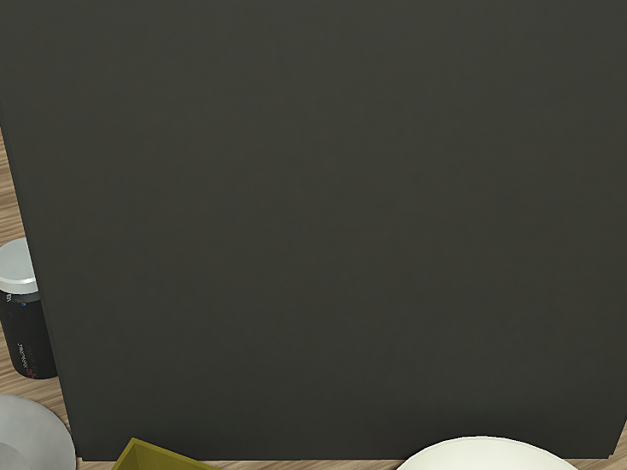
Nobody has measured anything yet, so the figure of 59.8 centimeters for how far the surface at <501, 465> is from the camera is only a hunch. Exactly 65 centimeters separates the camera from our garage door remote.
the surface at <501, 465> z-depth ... 65.8 centimeters.
